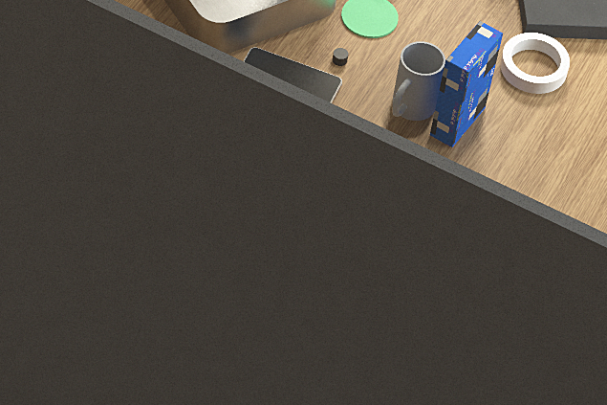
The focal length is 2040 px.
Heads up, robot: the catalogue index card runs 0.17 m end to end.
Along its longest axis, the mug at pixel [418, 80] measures 0.11 m.
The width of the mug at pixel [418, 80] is 0.06 m.
